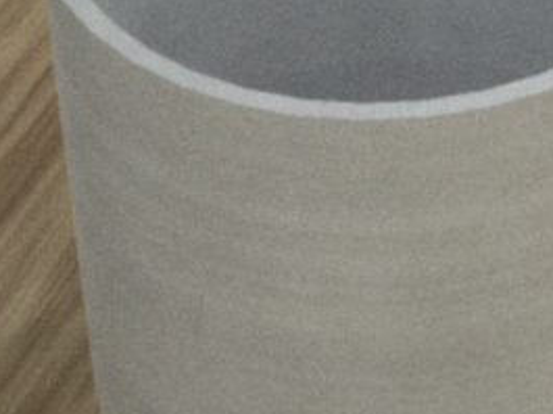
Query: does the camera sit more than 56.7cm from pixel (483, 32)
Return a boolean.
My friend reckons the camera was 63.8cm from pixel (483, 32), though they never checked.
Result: false
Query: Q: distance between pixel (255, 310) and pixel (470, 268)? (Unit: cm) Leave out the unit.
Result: 2.9
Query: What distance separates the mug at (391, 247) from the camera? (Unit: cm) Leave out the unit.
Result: 40.5
